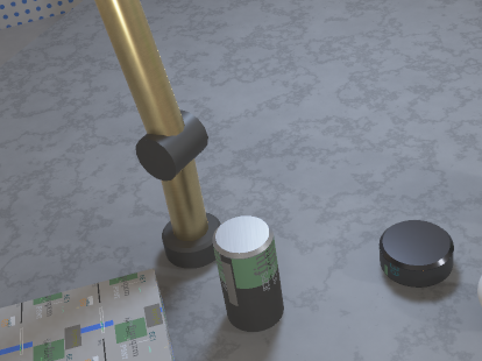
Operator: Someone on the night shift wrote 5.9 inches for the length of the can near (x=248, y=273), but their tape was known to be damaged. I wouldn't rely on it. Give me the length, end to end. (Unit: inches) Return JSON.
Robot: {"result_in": 5.2}
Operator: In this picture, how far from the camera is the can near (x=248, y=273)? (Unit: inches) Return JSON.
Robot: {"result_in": 30.6}
